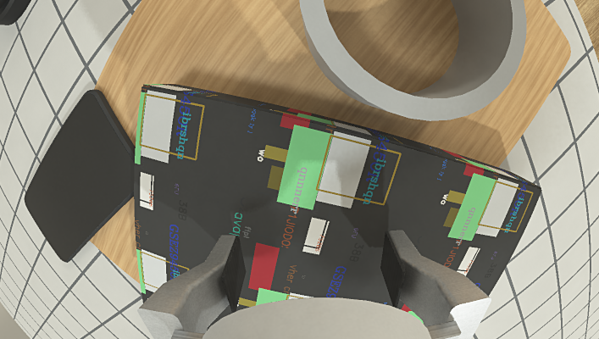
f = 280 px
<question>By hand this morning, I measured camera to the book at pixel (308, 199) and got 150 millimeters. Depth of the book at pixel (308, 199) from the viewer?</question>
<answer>150 millimeters</answer>
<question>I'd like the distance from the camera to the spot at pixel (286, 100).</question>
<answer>175 millimeters</answer>
